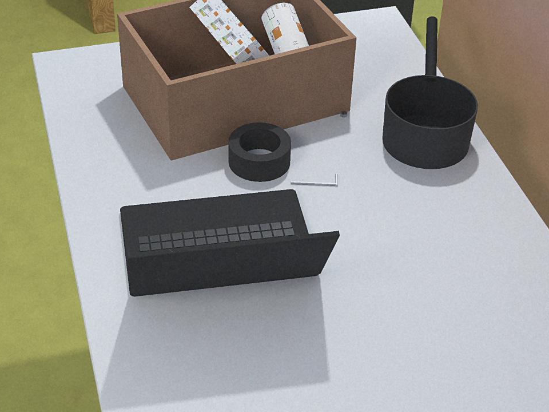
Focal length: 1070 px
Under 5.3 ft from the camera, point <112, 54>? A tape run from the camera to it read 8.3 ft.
no
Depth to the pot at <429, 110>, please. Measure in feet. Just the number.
7.8
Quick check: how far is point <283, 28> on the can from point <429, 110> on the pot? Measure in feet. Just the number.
1.2
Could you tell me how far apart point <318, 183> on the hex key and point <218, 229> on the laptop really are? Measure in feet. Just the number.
0.8
